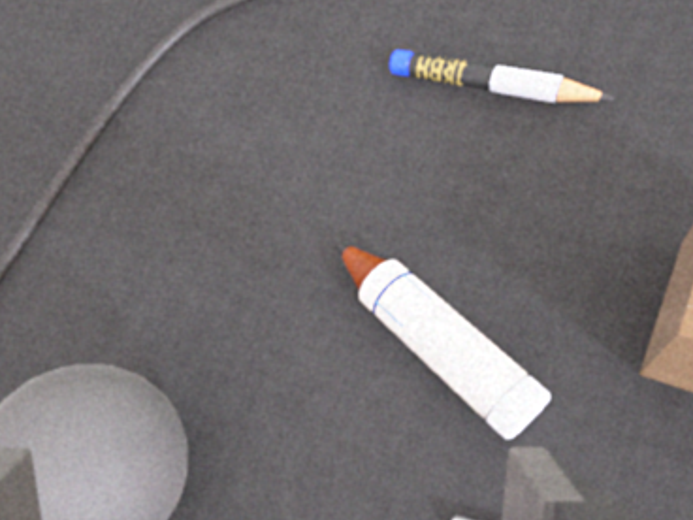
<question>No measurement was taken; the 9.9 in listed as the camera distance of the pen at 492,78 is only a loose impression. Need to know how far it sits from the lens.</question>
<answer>About 8.4 in.</answer>
